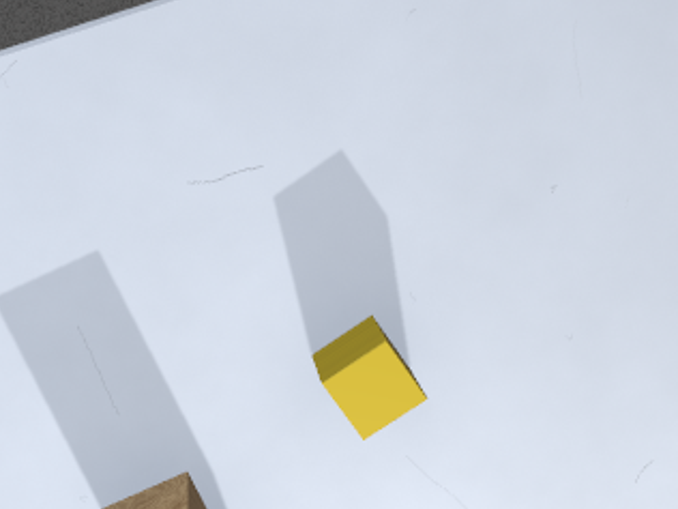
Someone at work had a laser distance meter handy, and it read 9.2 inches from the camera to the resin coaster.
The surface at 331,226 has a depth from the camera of 14.9 inches.
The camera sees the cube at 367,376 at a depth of 14.5 inches.
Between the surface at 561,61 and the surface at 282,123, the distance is 4.2 inches.
